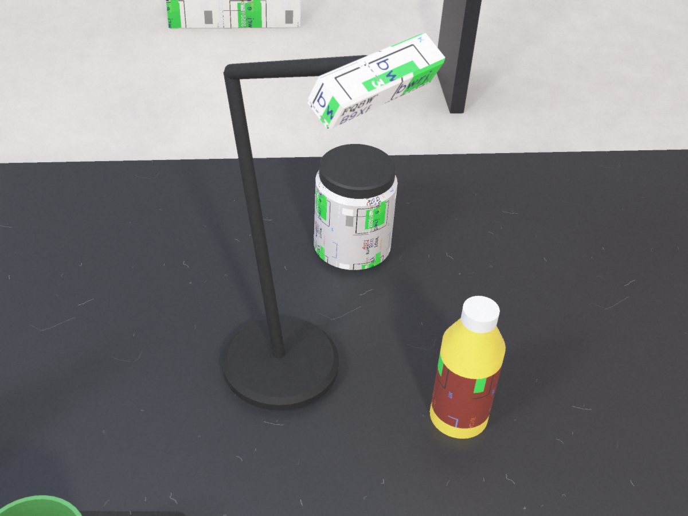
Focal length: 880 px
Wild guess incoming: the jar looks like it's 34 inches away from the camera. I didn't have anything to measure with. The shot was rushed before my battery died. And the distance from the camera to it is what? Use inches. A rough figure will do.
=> 35 inches.
